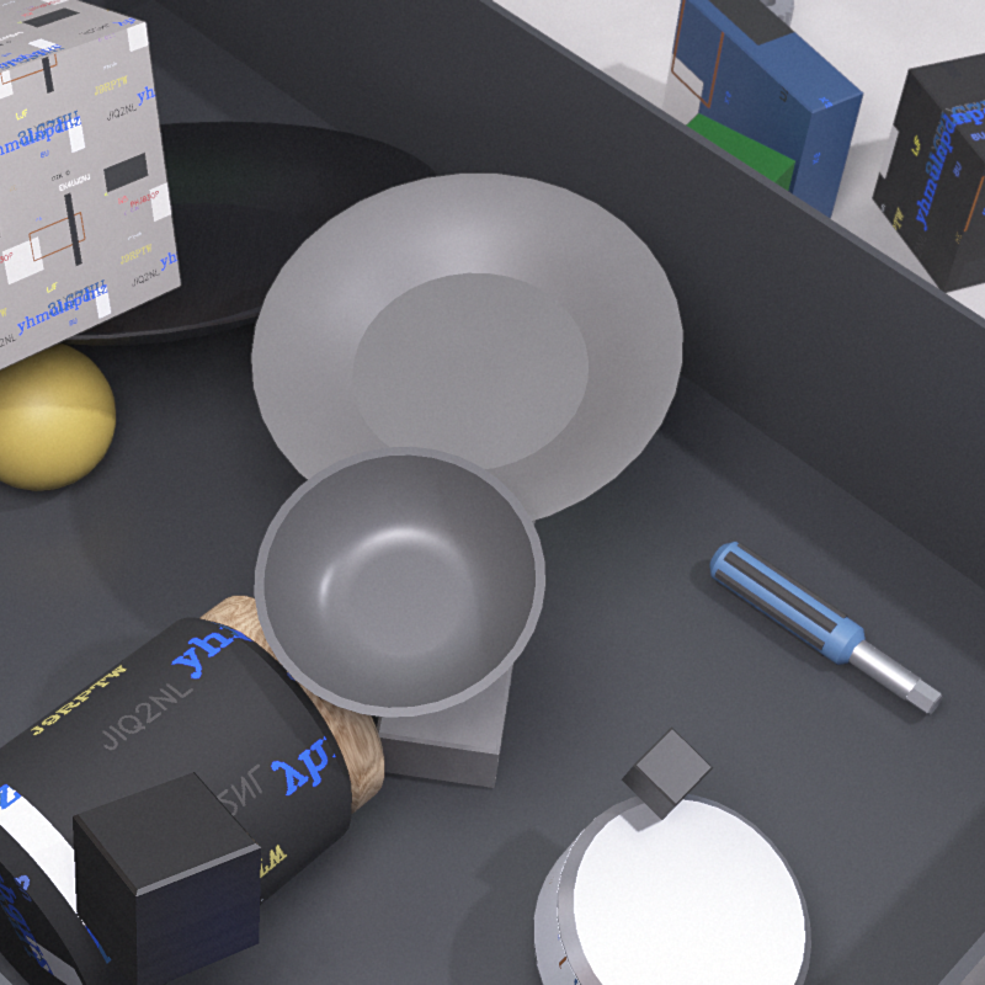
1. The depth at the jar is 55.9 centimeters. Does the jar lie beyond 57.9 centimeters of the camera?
No.
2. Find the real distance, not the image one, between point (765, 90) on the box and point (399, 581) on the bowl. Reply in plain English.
I get 31.3 centimeters.
